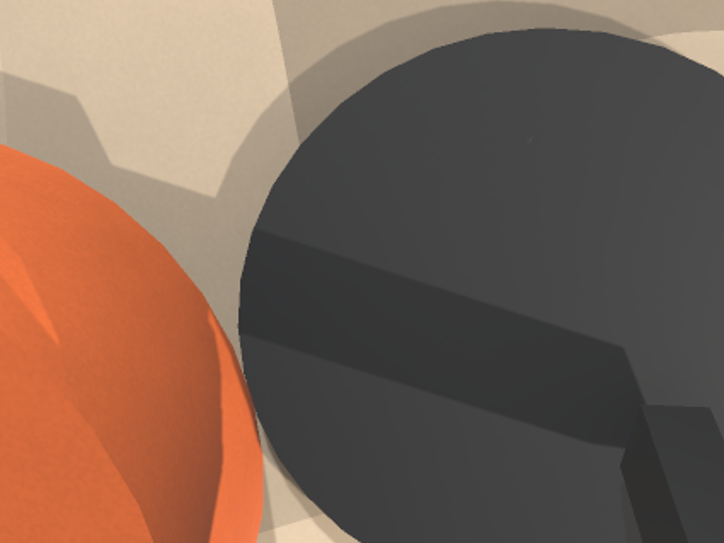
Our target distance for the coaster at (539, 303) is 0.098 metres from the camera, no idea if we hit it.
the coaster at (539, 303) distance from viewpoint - 0.133 metres
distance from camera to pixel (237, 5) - 0.128 metres
